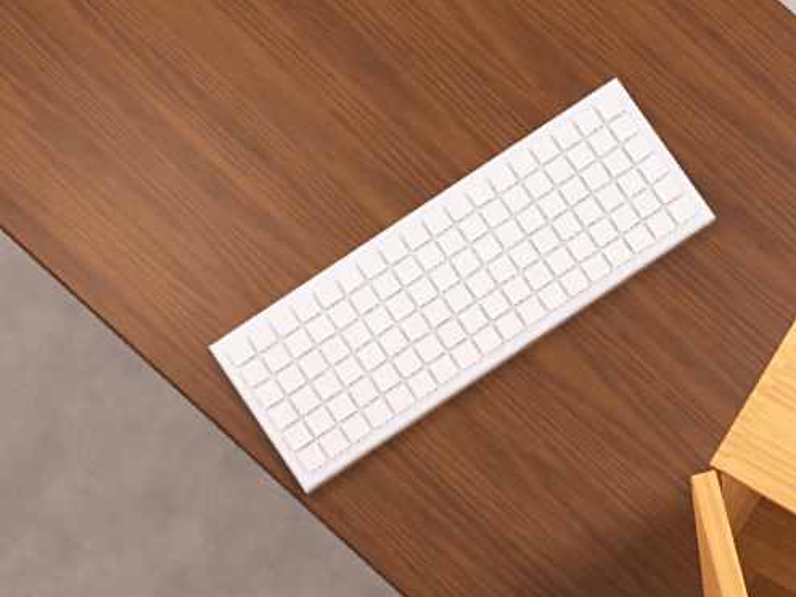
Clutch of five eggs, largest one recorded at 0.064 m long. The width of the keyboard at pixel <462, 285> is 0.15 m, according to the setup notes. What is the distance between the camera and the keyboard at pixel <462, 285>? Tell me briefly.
Depth: 2.81 m.
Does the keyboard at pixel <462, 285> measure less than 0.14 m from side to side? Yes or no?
No
